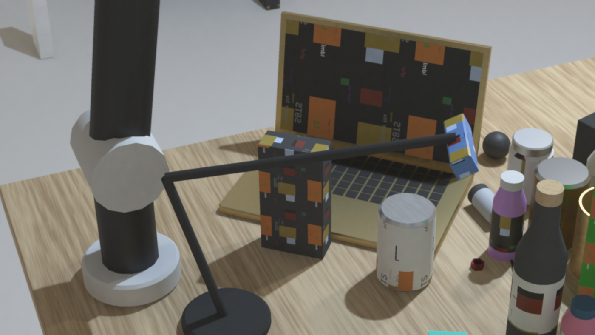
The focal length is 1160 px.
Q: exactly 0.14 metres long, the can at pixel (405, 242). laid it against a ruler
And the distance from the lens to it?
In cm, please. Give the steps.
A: Actual span = 14.0 cm, as given
Opposite edges: (404, 291), (407, 193)
Span in the image = √((407 - 404)² + (291 - 193)²) = 98 px
Depth = focal length × actual span / span in the image = 1160 × 14.0 / 98 = 165.7 cm
